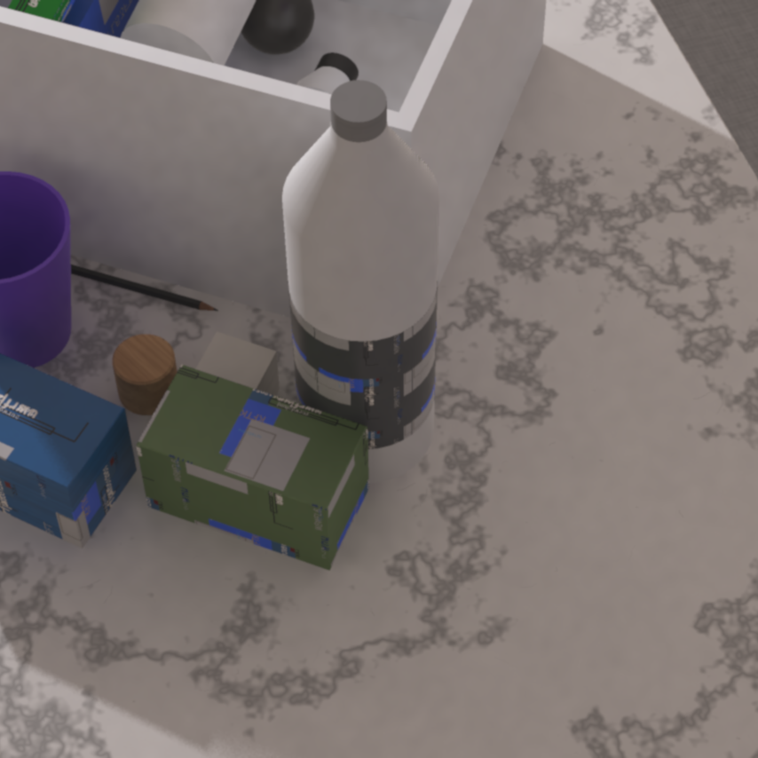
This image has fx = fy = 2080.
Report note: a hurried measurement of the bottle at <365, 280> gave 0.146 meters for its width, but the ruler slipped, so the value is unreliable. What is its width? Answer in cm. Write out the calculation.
Depth ≈ 119.3 cm
Opposite edges: (288, 281), (437, 281)
Span in pixels = 437 − 288 = 149 px
True span = depth × span in pixels / focal length = 119.3 × 149 / 2080 = 8.5 cm
